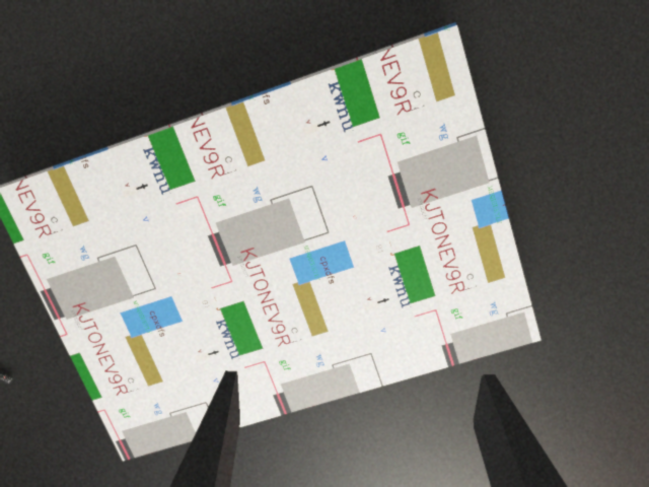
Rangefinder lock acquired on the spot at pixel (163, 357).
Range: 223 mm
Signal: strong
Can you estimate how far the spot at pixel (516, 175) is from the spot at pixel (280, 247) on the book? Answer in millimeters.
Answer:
About 90 mm
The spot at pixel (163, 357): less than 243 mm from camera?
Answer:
Yes
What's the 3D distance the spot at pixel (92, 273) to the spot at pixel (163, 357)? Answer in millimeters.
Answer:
About 40 mm
